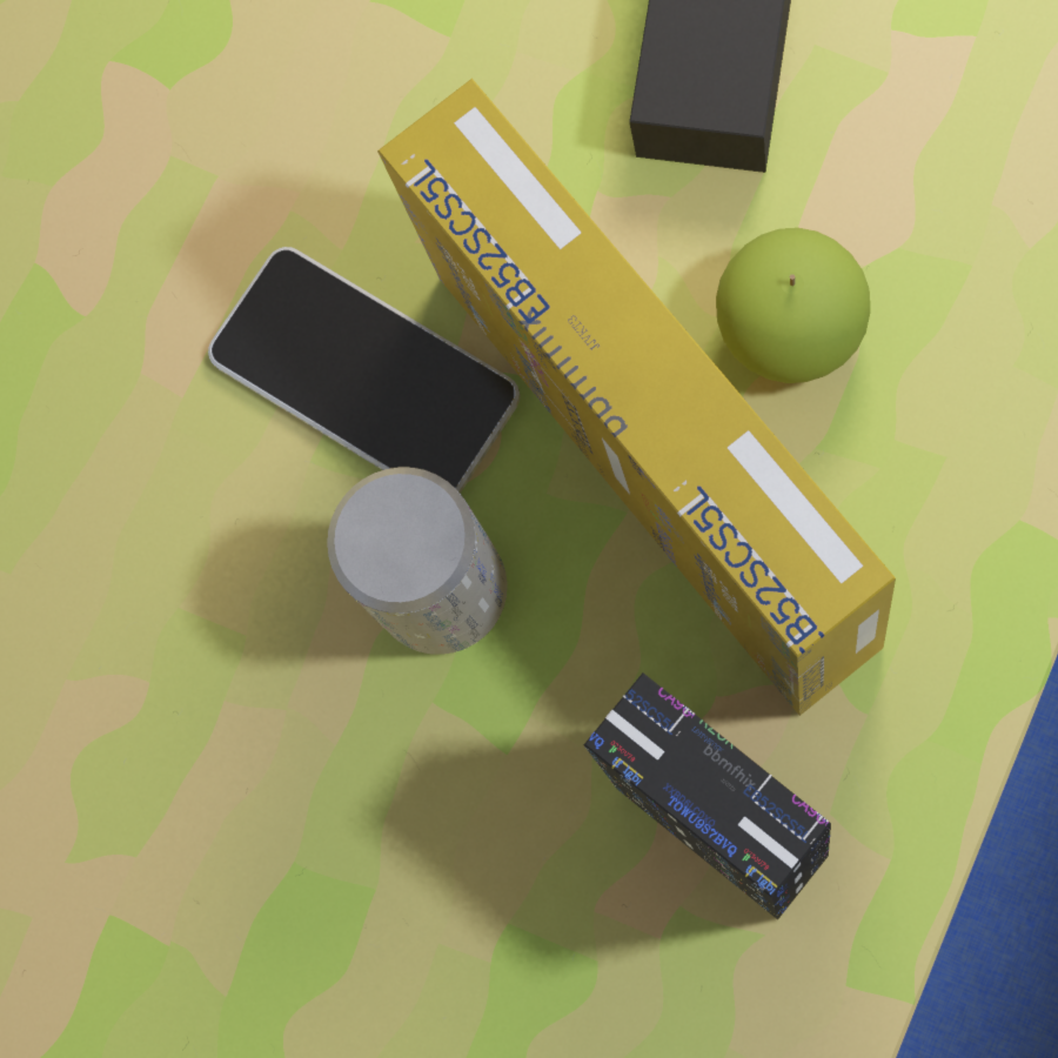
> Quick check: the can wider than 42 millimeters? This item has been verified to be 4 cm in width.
No.
